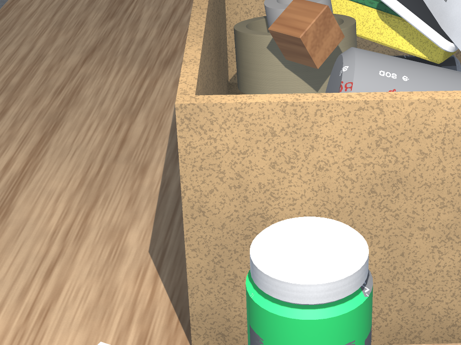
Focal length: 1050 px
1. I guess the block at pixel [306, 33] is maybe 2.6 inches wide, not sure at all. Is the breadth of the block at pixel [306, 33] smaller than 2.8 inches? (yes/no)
yes
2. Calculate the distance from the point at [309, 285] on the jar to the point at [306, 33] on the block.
11.1 inches
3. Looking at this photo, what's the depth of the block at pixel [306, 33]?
28.2 inches
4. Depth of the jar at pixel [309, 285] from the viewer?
18.6 inches
